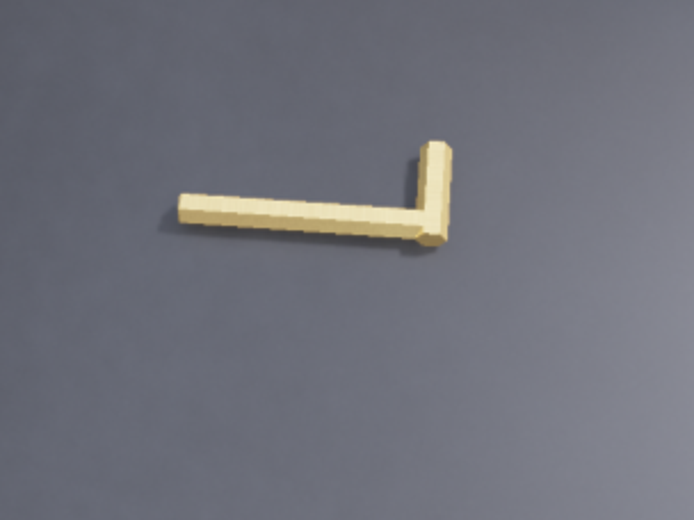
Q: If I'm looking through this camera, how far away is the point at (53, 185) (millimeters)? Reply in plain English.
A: The point at (53, 185) has a depth from the camera of 271 mm.
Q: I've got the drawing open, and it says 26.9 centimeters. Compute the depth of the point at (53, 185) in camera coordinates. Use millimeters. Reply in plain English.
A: The depth of the point at (53, 185) is 269 mm.
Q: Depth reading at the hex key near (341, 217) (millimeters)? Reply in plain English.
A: The distance between the lens and the hex key near (341, 217) is 260 mm.
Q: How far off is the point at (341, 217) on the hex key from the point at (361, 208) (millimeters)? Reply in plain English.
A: The Euclidean distance from the point at (341, 217) on the hex key to the point at (361, 208) measures 4 mm.
